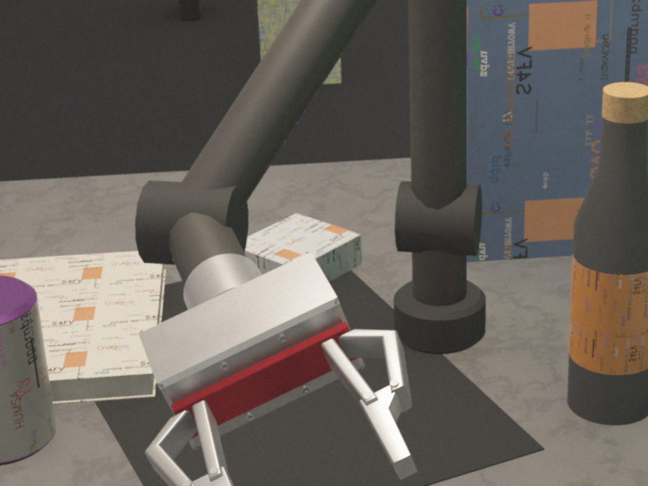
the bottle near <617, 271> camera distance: 898 mm
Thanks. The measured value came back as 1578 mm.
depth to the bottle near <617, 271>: 1578 mm
